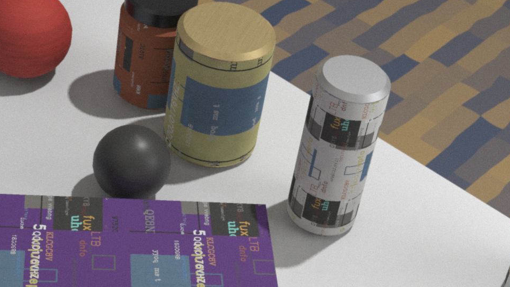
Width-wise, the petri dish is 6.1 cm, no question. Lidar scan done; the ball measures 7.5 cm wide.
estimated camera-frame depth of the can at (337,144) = 117.9 cm
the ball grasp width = 7.5 cm
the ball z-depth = 120 cm
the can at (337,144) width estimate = 7 cm
